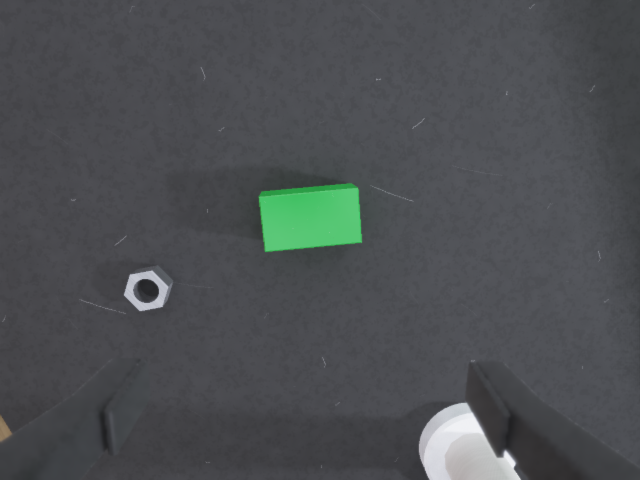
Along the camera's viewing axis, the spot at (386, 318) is 0.41m out.
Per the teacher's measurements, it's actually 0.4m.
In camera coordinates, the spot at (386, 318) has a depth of 0.4m.
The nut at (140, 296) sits 0.37m from the camera.
